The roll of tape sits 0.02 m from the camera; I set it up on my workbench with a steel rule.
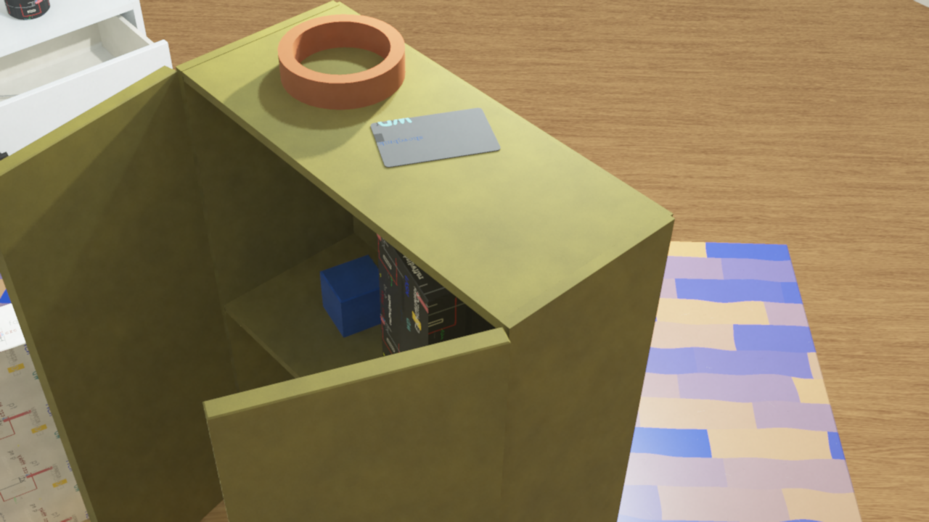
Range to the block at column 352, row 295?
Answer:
About 1.008 m.
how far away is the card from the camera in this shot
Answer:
About 0.828 m.
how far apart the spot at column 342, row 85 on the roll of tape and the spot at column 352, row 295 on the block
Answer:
About 0.234 m.
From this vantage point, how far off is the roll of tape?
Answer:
It looks closer to 0.838 m, so I'd double-check that 0.02 m.
